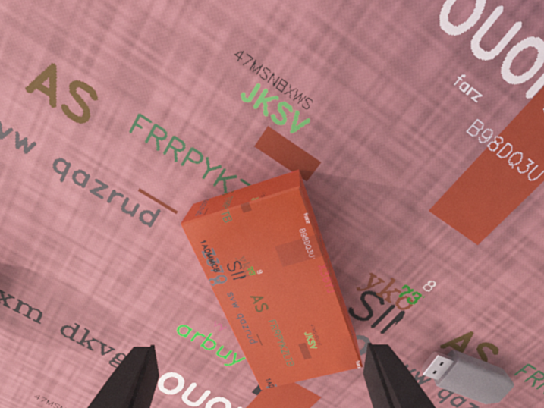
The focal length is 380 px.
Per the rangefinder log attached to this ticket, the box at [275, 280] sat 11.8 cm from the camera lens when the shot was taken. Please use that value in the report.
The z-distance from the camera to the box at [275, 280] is 11.8 cm.
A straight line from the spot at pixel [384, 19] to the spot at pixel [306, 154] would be 4.4 cm long.
